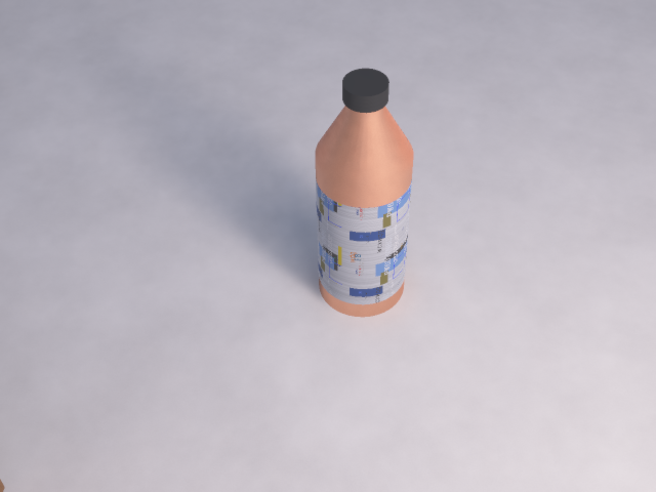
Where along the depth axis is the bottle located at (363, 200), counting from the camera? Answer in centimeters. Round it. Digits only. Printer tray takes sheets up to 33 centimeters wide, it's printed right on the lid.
61
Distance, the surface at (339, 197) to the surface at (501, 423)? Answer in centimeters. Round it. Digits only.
19
